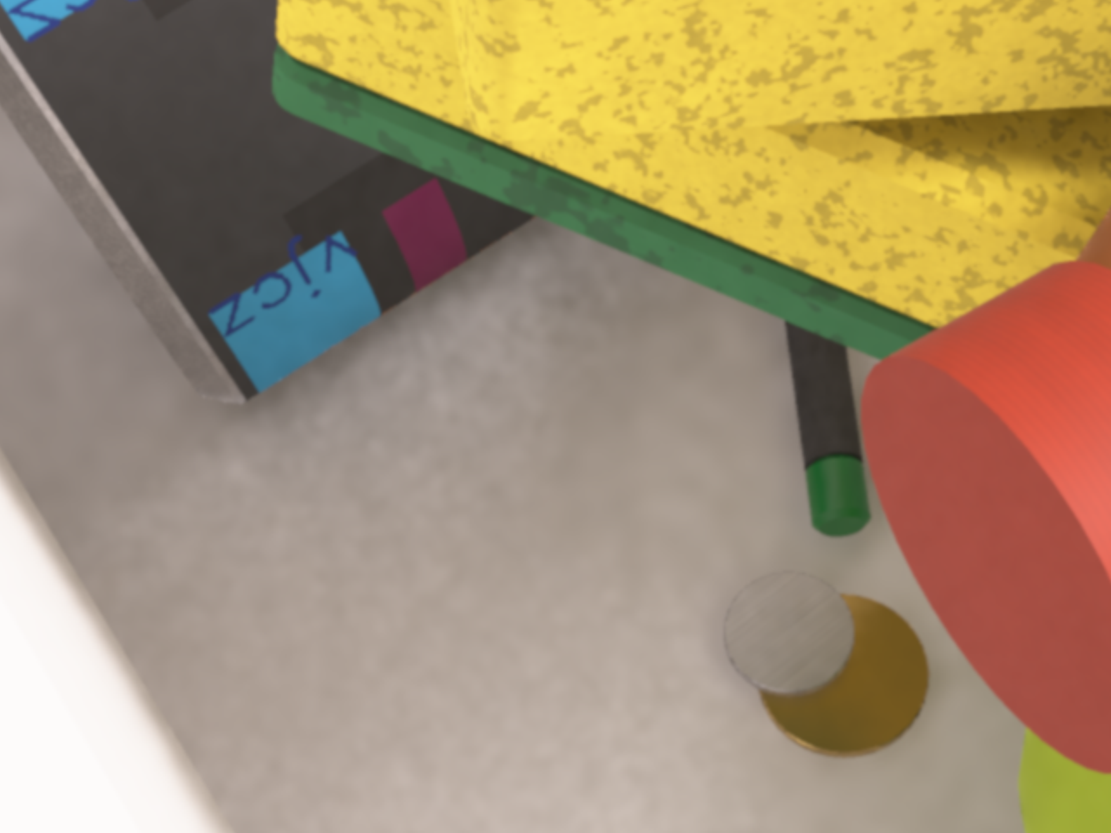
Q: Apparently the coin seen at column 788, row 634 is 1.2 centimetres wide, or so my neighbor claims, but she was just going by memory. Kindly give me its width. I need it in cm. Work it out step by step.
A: Depth ≈ 32.8 cm
Opposite edges: (724, 634), (853, 634)
Size in the image = 853 - 724 = 129 px
Focal length ≈ 2290 px
Real size = depth × size in the image / focal length = 32.8 × 129 / 2290 = 1.8 cm
